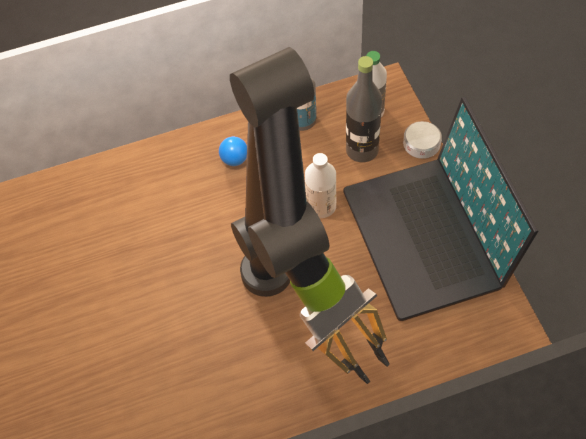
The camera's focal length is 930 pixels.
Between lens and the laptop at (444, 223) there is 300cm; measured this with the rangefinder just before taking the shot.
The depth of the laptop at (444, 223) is 300cm.
